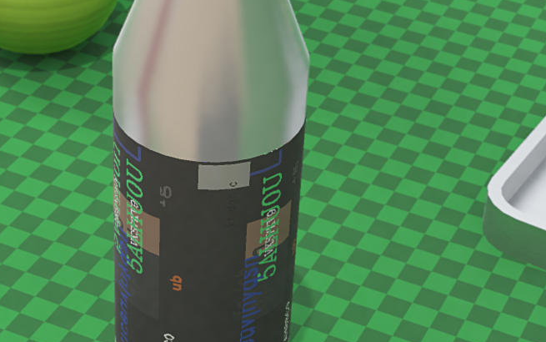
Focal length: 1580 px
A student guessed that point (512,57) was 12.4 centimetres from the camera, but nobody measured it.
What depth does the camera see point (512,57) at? 59.7 centimetres
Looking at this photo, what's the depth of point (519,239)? 49.3 centimetres
